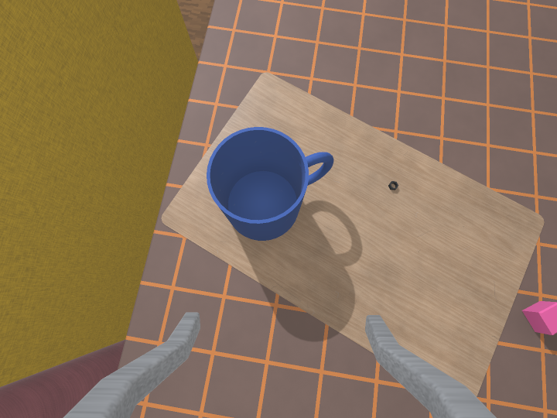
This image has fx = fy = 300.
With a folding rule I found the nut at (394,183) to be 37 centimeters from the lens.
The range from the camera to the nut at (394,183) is 37 centimeters.
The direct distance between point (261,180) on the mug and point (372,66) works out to 22.2 centimeters.
